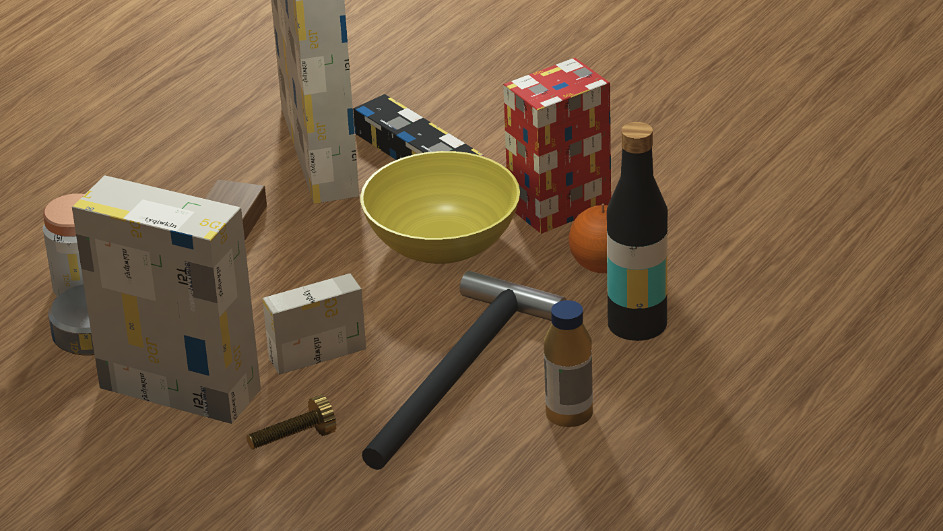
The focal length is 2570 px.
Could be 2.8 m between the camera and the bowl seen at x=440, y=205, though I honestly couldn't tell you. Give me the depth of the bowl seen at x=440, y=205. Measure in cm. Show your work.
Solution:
Actual span ≈ 16.2 cm
Opposite edges: (362, 207), (516, 207)
Span in pixels = 516 - 362 = 154 px
Depth = focal length * actual span / span in pixels = 2570 * 16.2 / 154 = 270.4 cm
